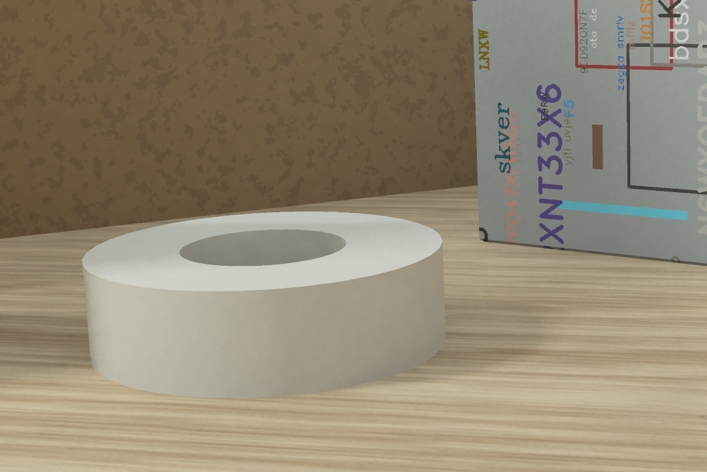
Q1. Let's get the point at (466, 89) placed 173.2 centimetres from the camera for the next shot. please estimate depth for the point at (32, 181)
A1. roughly 40.5 centimetres

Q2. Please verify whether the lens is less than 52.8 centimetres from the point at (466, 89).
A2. yes

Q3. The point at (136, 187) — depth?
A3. roughly 41.5 centimetres

